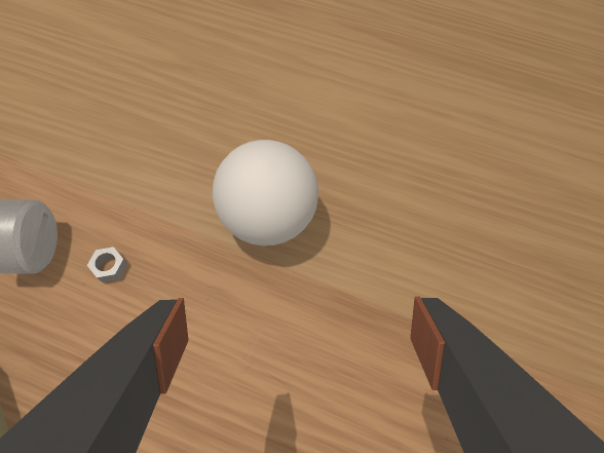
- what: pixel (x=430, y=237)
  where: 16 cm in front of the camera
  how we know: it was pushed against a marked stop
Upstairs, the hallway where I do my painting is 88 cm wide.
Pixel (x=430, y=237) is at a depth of 16 cm.
